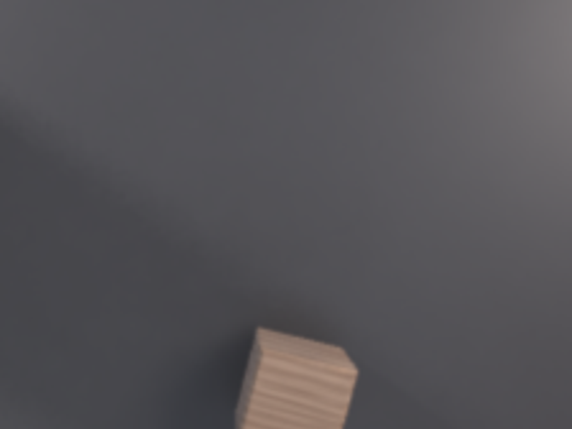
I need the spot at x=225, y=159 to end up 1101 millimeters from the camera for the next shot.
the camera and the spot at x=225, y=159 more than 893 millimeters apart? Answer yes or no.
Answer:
No.
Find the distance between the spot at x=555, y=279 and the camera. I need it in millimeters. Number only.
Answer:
231
